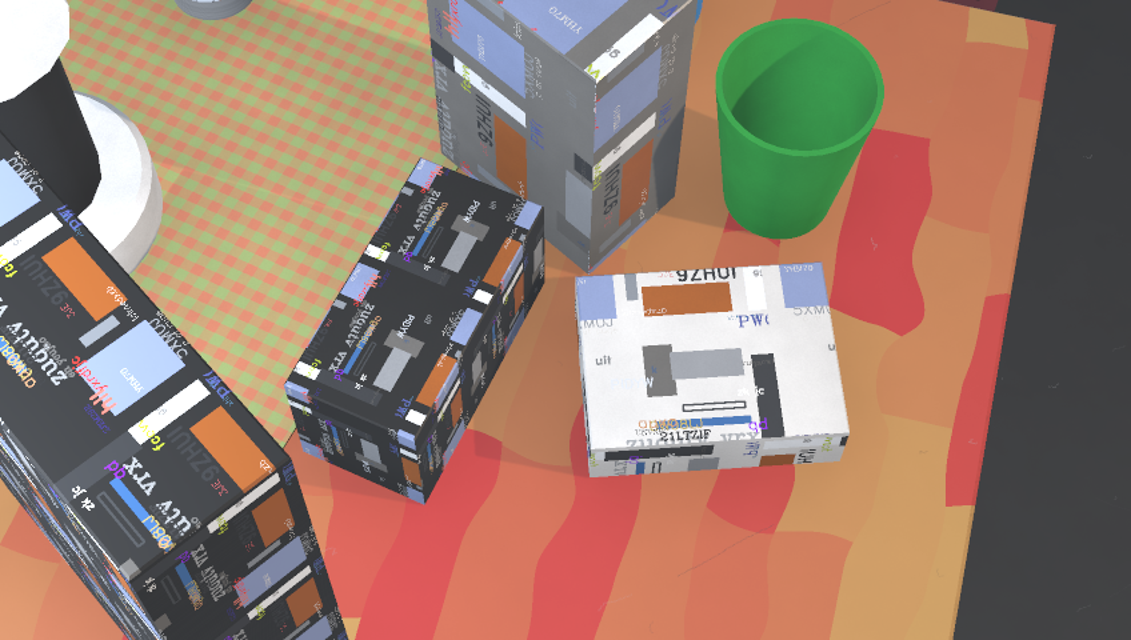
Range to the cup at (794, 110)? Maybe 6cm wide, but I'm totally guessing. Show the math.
Physical size ≈ 7.0 cm
Edges: (716, 91), (854, 159)
Size in the image = √((854 − 716)² + (159 − 91)²) = 154 px
Focal length ≈ 1780 px
Depth = focal length × physical size ÷ size in the image = 1780 × 7.0 ÷ 154 = 80.9 cm
